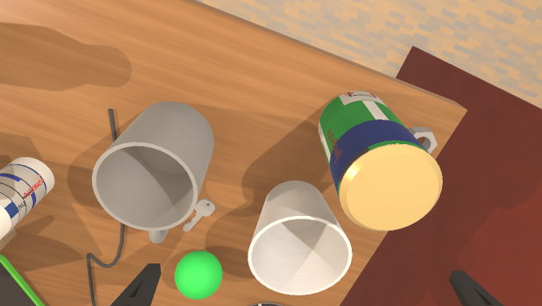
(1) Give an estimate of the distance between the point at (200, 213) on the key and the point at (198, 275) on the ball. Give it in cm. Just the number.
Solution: 6.3
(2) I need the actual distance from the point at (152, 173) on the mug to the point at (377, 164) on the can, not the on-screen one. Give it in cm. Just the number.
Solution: 21.8
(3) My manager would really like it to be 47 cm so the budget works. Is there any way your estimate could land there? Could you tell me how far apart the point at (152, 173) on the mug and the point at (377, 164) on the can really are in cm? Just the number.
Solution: 21.8
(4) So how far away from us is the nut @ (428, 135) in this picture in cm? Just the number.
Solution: 32.8
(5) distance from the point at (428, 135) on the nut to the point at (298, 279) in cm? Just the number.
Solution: 18.1
